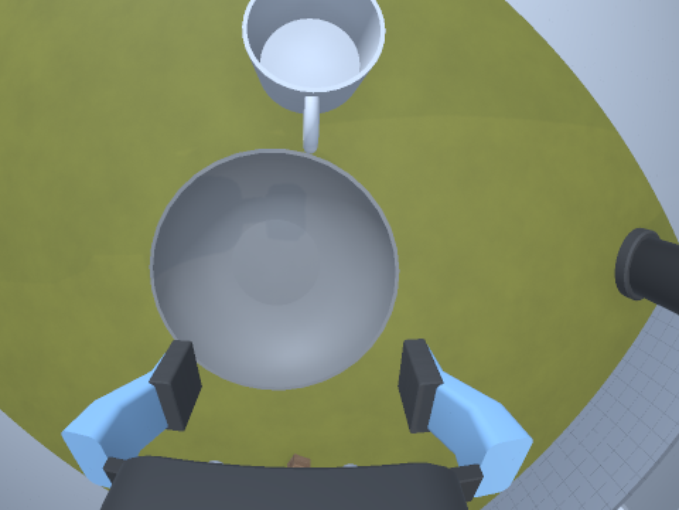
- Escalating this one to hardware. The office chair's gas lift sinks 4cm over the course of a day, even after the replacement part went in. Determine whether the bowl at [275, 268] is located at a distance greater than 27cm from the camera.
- yes
